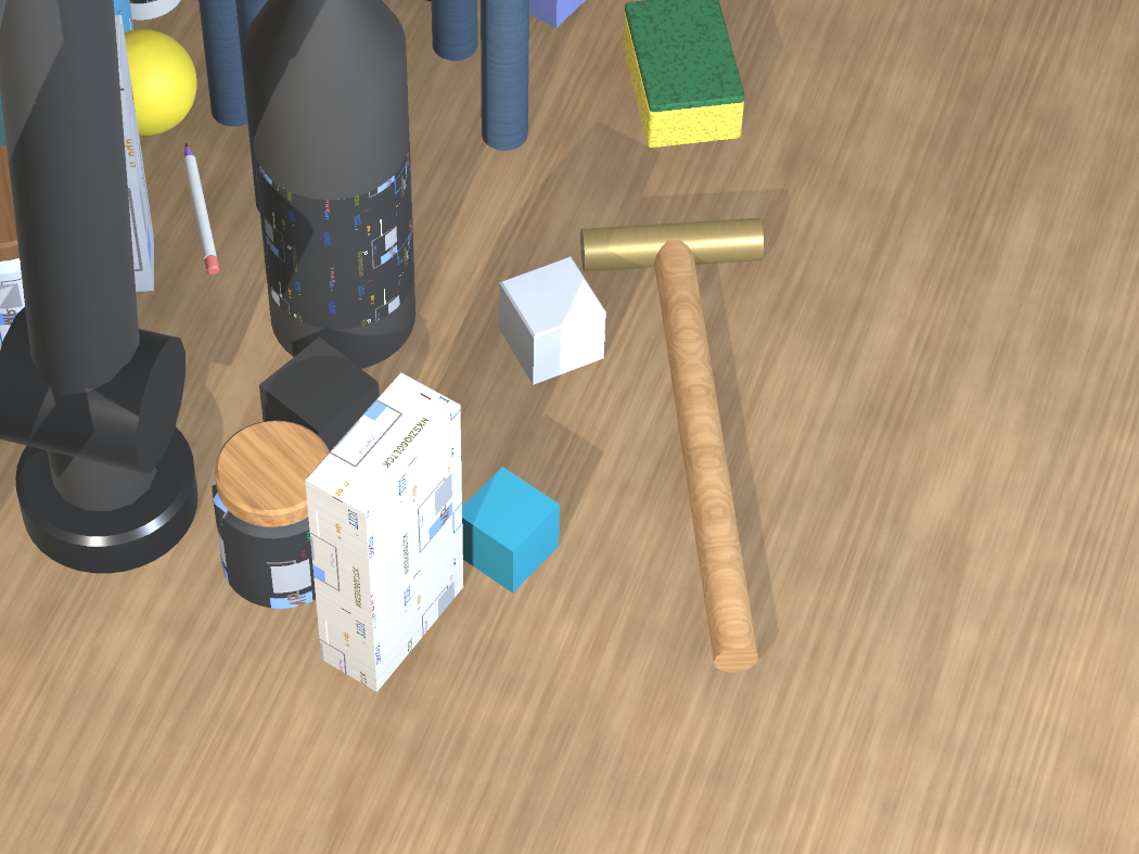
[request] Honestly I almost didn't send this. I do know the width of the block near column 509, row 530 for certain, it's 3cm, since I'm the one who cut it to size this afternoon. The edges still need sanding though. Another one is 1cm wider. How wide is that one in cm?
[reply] 4cm.
